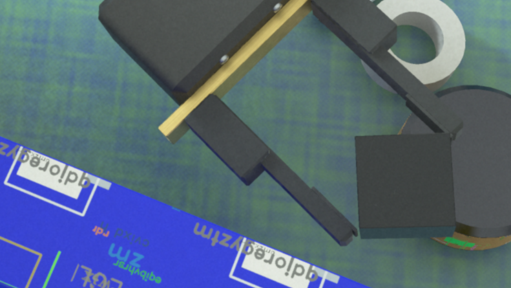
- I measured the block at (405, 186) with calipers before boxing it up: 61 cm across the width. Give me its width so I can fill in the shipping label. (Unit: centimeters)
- It looks closer to 4 cm, so I'd double-check that 61 cm.
